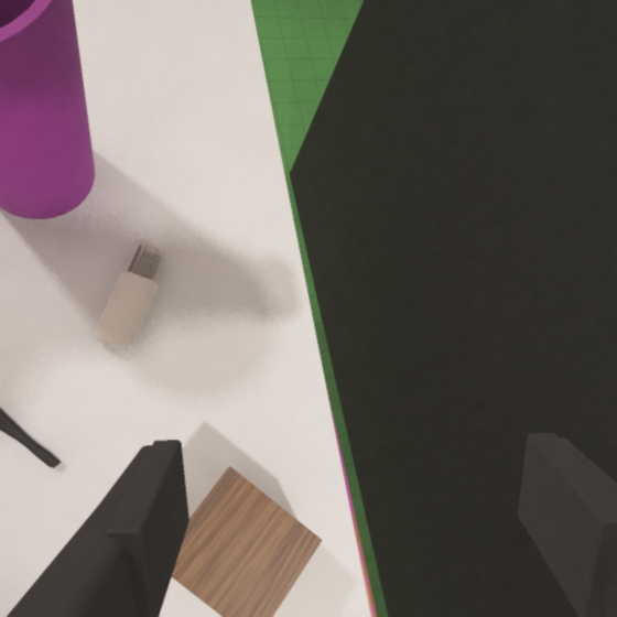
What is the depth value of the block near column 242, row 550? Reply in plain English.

Roughly 17.3 centimetres from the viewpoint.

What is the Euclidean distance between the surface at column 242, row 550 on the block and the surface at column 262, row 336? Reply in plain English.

Just about 9.4 centimetres.

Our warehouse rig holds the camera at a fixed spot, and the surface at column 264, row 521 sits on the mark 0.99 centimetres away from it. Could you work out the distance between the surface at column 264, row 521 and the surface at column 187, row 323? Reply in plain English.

Looks like 9.5 centimetres.

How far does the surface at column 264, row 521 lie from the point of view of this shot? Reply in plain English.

That 0.99 centimetres doesn't fit this picture. I'd estimate 17.7 centimetres.

